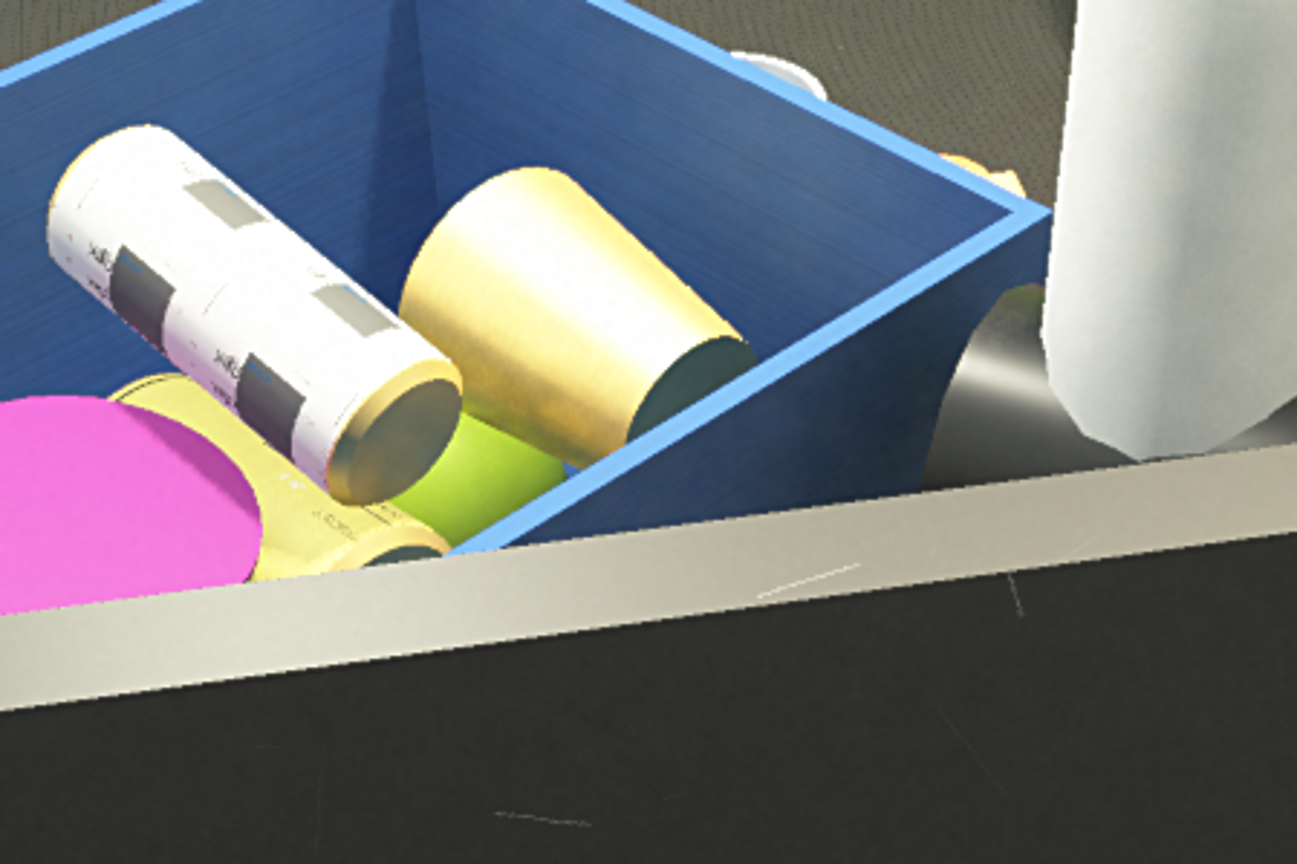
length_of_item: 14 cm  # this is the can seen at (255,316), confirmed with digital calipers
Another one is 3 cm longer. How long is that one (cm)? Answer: 17 cm.
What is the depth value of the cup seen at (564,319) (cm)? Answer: 88.9 cm.
